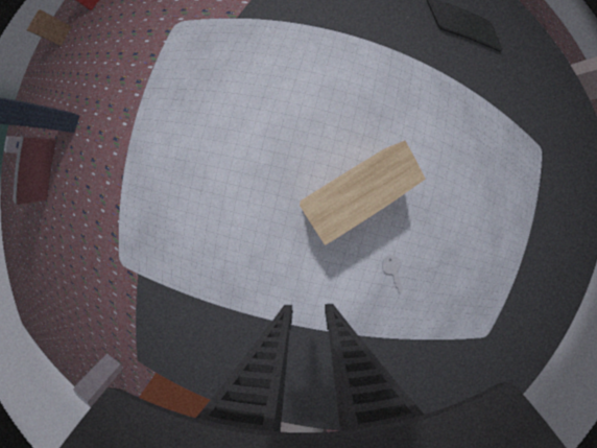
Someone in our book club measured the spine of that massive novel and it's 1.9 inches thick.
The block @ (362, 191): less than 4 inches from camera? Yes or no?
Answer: no
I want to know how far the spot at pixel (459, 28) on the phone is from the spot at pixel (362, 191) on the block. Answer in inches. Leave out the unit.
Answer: 12
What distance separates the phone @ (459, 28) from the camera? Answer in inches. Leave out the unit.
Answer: 6
